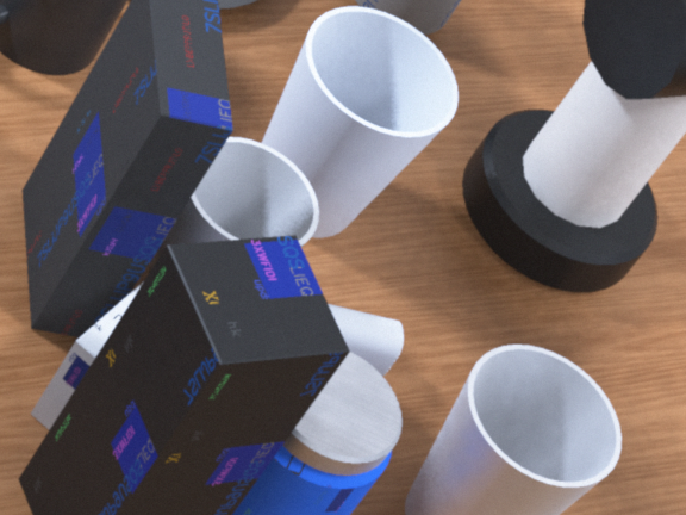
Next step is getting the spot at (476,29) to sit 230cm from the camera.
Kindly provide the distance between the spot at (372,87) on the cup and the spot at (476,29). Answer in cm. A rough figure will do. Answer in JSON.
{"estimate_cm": 19}
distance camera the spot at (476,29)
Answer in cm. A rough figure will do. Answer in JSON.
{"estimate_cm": 207}
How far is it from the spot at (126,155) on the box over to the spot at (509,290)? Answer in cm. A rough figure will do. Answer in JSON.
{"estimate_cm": 34}
